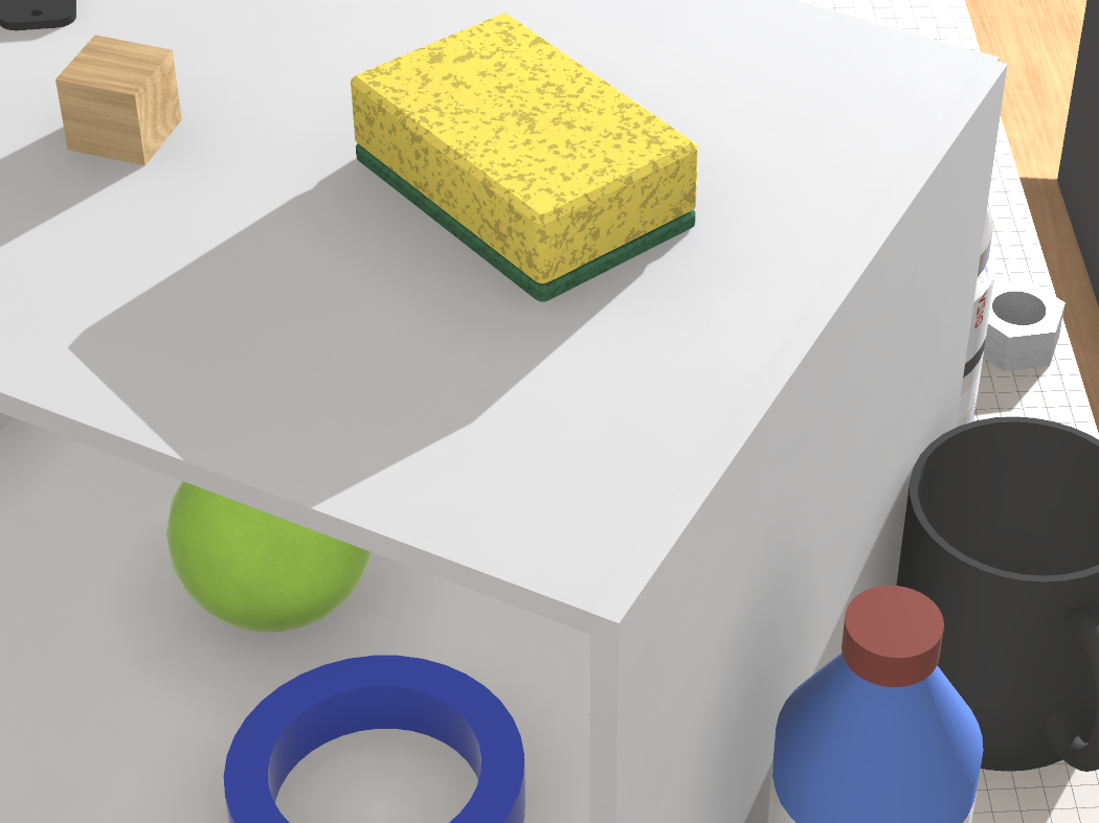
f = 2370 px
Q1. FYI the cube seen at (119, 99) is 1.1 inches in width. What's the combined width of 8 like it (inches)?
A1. 8.8 inches

